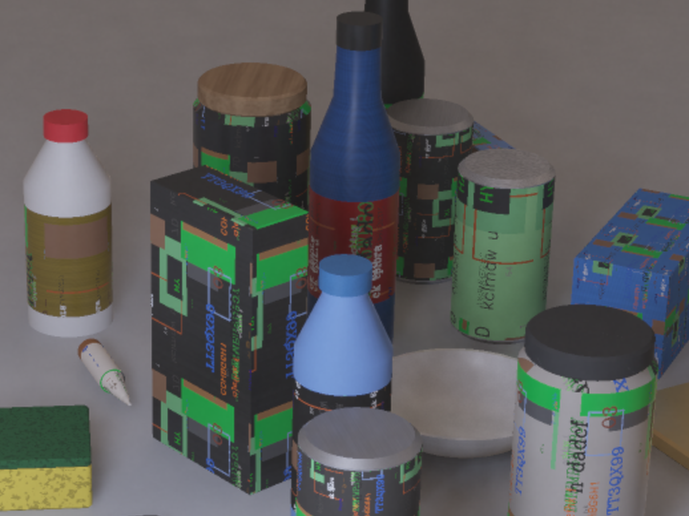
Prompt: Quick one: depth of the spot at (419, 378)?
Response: roughly 1.53m

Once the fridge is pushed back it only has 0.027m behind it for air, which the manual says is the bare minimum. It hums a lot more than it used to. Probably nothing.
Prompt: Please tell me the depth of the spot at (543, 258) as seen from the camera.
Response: roughly 1.6m

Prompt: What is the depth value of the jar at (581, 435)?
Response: roughly 1.3m

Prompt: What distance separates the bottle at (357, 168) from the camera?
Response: roughly 1.53m

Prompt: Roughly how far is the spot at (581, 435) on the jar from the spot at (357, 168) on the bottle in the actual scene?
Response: roughly 0.3m

